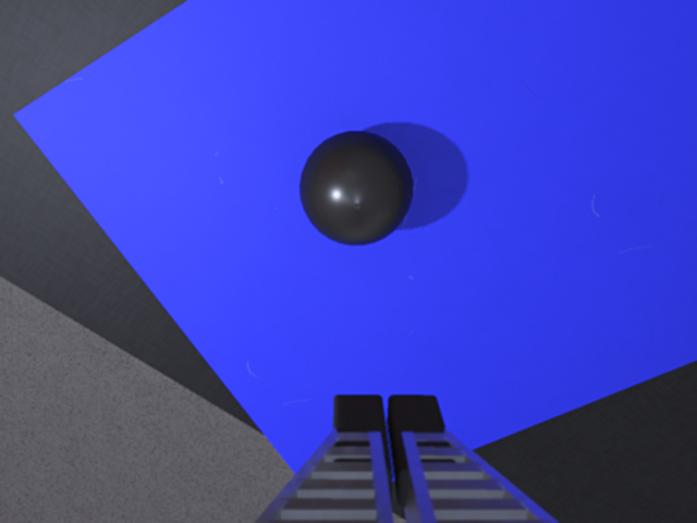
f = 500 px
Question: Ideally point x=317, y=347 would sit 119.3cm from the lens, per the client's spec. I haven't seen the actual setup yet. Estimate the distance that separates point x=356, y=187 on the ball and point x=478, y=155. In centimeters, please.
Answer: 9.7cm.

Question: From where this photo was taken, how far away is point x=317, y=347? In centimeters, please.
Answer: 35.9cm.

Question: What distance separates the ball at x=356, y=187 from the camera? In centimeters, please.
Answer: 24.9cm.

